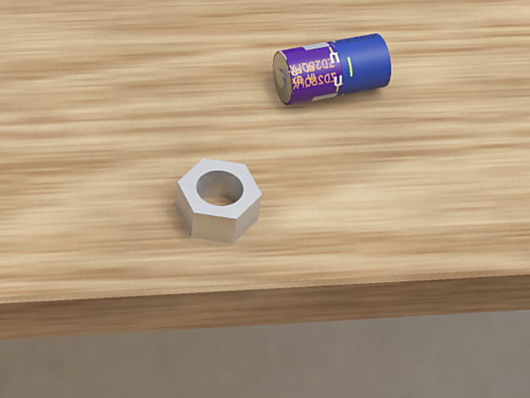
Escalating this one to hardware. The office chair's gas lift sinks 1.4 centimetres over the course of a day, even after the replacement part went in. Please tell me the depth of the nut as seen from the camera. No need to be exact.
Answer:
72 centimetres
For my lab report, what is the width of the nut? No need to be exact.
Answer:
4 centimetres
